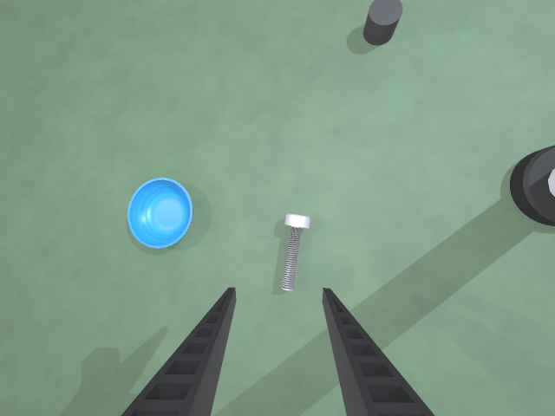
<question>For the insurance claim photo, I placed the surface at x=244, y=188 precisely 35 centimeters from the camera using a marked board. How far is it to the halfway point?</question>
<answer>That comes to 17.5 centimeters.</answer>
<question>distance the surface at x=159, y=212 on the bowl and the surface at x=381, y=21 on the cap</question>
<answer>Straight line: 41.8 centimeters.</answer>
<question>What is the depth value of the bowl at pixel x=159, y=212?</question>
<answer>The camera is 36.1 centimeters from the bowl at pixel x=159, y=212.</answer>
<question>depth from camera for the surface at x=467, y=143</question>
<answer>31.2 centimeters.</answer>
